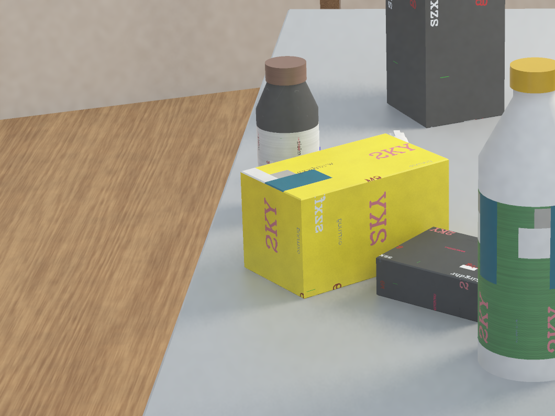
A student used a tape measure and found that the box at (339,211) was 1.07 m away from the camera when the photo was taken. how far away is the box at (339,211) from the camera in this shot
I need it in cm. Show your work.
Depth = 107.0 cm, as given
No estimate is needed, so the answer is 107.0 cm.
